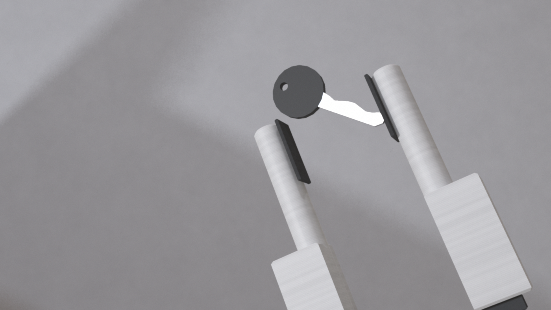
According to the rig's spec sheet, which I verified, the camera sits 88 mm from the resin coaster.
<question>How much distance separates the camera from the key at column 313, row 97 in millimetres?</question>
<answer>328</answer>
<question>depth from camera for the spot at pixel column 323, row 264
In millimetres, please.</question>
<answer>306</answer>
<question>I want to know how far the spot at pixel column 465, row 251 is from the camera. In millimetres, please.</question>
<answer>285</answer>
